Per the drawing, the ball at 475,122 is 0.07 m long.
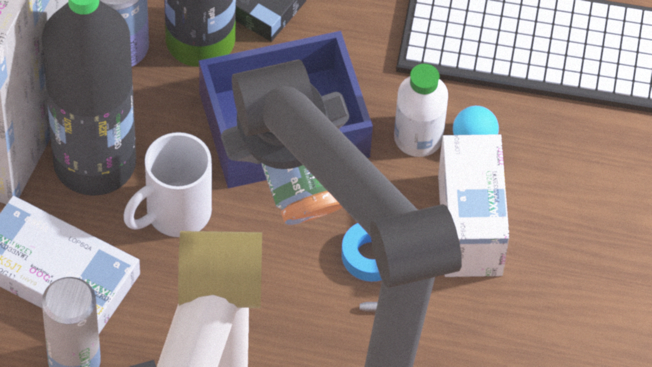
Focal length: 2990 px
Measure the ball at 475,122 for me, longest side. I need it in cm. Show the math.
Actual size = 7.0 cm (from the question)
No estimate is needed, so the answer is 7.0 cm.
